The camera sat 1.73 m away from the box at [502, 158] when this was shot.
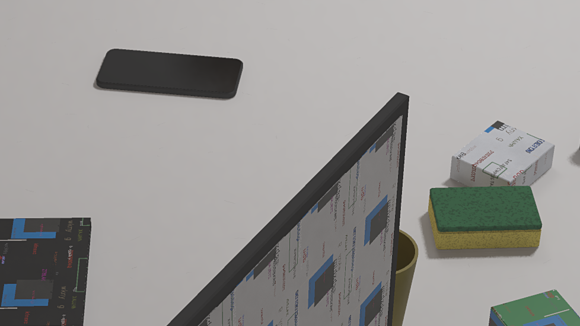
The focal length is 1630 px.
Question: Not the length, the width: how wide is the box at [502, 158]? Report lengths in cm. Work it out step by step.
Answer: Depth ~ 173.0 cm, as given
Endpoints: (465, 145), (538, 177)
Apparent size = sqrt((538 - 465)**2 + (177 - 145)**2) = 80 px
Real size = depth * apparent size / focal length = 173.0 * 80 / 1630 = 8.5 cm
